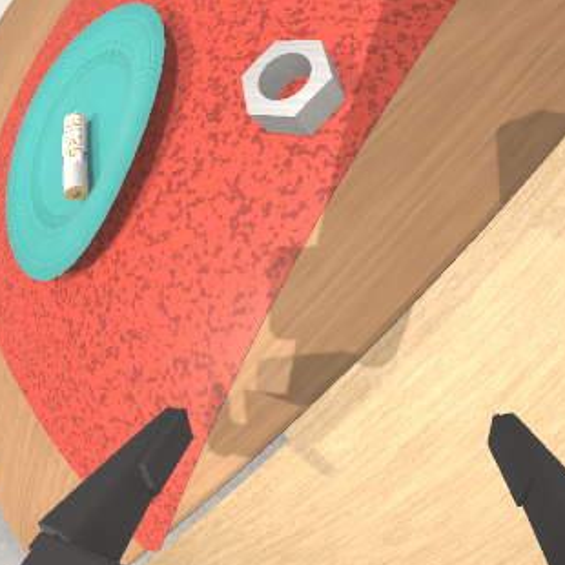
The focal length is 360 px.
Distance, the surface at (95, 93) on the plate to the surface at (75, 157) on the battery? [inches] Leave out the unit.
2.1
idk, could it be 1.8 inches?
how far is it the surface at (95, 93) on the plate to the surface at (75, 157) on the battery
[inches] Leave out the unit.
2.1
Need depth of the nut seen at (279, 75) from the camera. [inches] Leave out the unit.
4.8
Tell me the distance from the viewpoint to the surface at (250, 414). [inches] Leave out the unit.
5.3
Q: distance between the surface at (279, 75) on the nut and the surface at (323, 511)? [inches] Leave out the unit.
42.6
